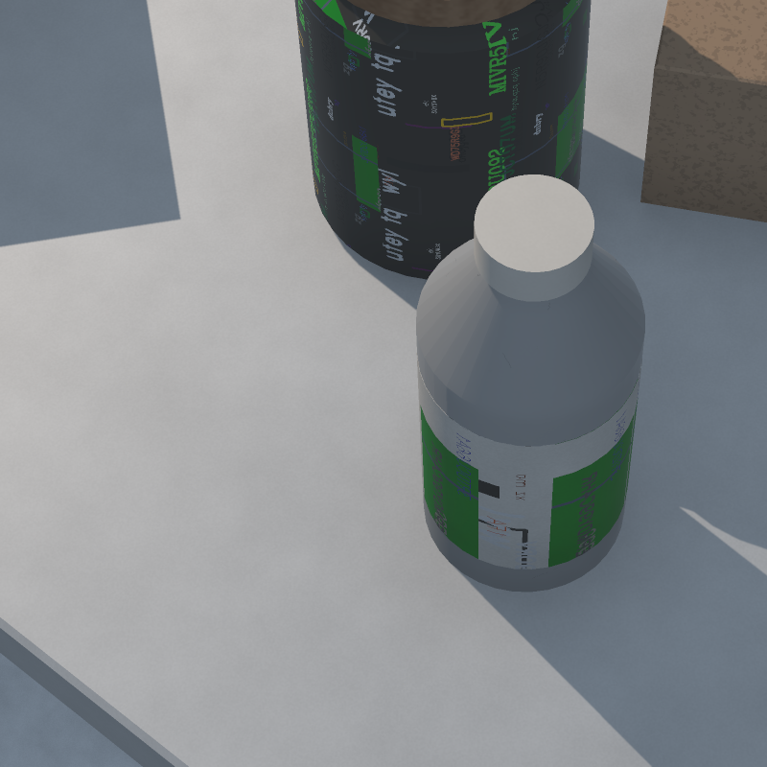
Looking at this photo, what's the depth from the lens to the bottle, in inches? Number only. 22.9
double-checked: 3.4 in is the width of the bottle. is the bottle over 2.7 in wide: yes
